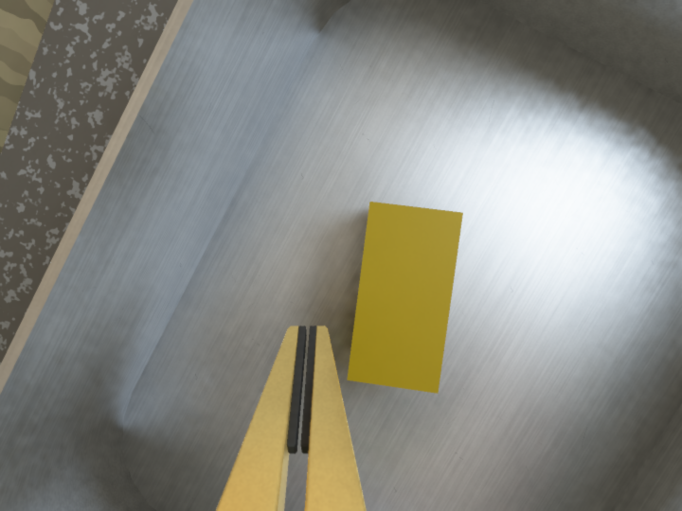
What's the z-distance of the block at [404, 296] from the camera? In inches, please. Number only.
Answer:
5.6
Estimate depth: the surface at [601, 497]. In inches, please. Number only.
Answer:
6.9
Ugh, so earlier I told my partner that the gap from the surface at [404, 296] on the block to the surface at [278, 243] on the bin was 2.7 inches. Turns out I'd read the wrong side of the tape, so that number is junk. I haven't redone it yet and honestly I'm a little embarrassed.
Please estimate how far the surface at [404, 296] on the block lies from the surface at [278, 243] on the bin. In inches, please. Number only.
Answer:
2.6
